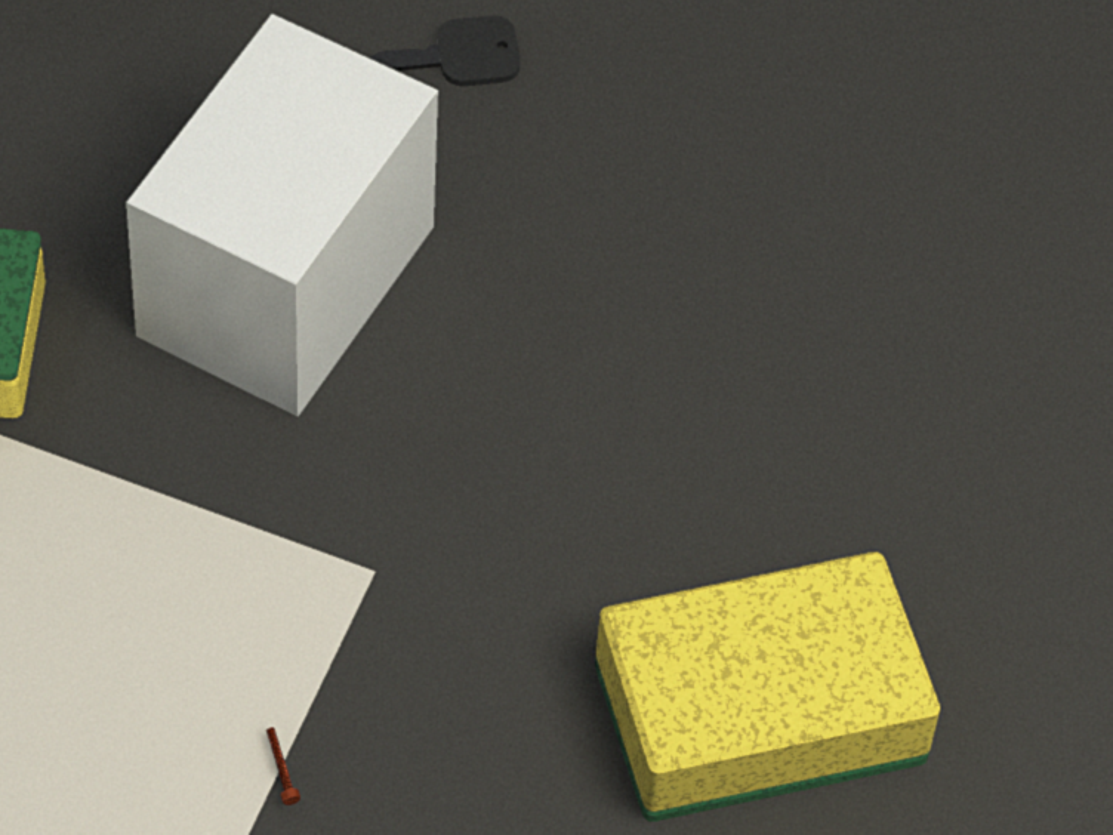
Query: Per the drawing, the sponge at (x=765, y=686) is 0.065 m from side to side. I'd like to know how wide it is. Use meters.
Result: 0.065 m
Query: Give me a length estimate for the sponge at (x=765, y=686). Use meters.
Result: 0.094 m
